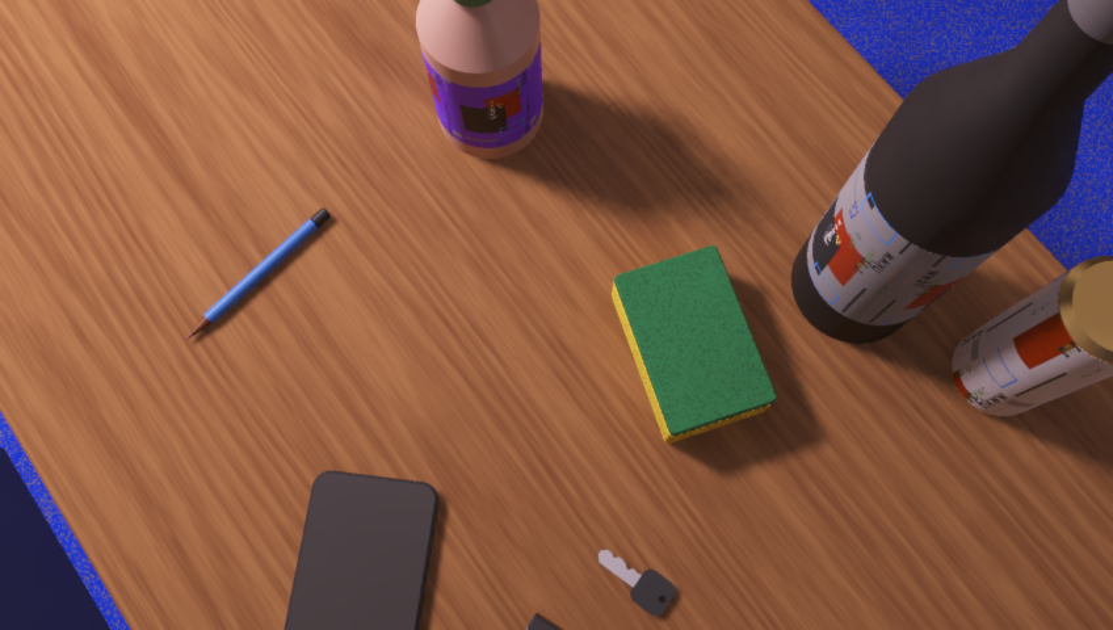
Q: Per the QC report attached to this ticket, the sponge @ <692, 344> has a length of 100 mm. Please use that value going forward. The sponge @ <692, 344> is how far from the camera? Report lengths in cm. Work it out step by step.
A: Actual size = 10.0 cm (from the question)
Opposite edges: (663, 261), (723, 425)
Size in the image = √((723 − 663)² + (425 − 261)²) = 175 px
Focal length ≈ 950 px
Distance from the camera = focal length × actual size / size in the image = 950 × 10.0 / 175 = 54.3 cm
